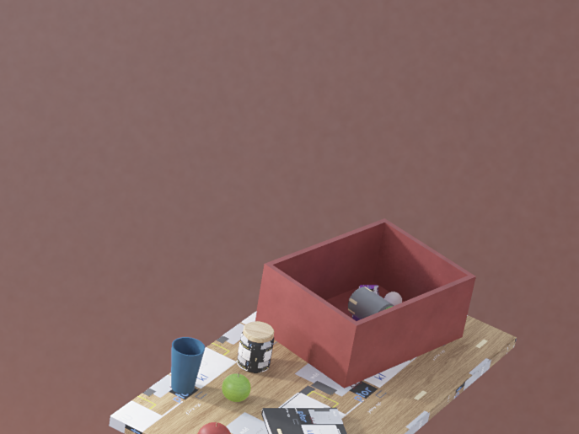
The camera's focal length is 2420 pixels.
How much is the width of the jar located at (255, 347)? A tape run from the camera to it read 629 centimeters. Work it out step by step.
Depth ≈ 629.0 cm (from the question)
Endpoints: (239, 344), (271, 350)
Span in the image = √((271 - 239)² + (350 - 344)²) = 33 px
Actual span = depth × span in the image / focal length = 629.0 × 33 / 2420 = 8.6 cm
